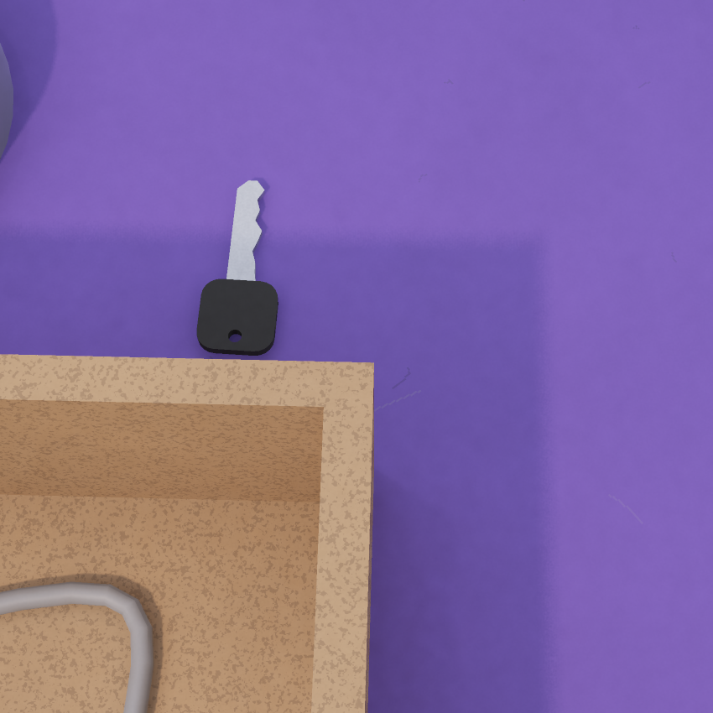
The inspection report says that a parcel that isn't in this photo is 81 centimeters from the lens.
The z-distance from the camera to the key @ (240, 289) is 43.8 centimeters.
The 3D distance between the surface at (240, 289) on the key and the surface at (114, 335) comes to 3.9 centimeters.
